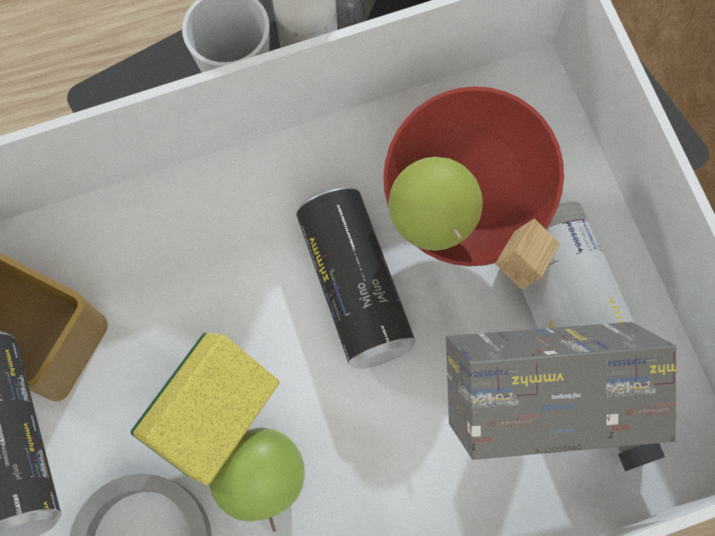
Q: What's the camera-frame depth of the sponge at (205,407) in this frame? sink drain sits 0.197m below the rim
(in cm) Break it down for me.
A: Real size ≈ 8.9 cm
Edge pixels: (167, 461), (247, 353)
Size in the image = √((247 − 167)² + (461 − 353)²) = 134 px
Focal length ≈ 960 px
Distance = focal length × real size ÷ size in the image = 960 × 8.9 ÷ 134 = 63.8 cm
